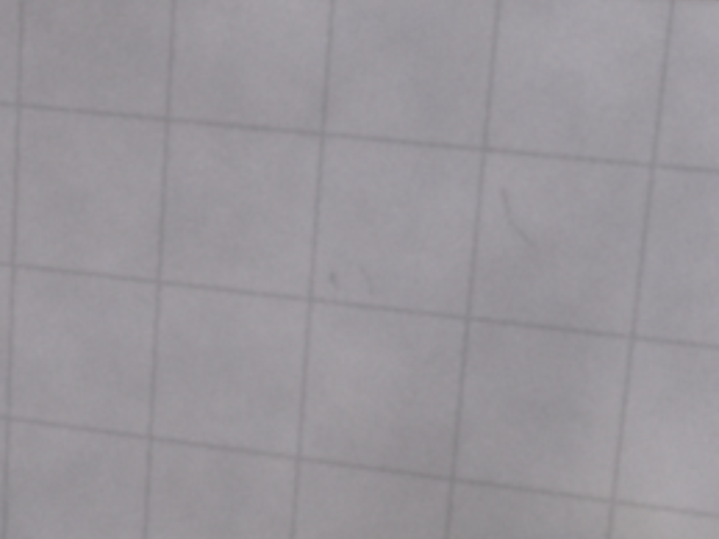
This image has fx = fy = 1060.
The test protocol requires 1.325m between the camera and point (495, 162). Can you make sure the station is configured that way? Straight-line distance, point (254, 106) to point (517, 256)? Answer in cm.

6.7 centimeters

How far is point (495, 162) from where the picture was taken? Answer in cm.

23 centimeters

